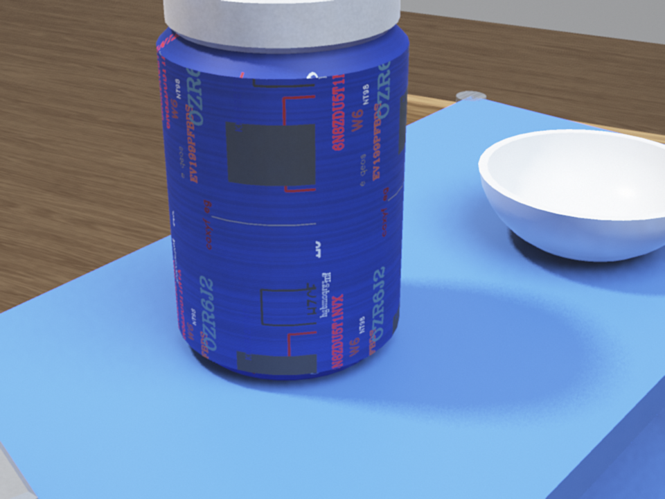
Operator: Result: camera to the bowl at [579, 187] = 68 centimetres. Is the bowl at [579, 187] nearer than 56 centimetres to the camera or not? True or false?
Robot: false
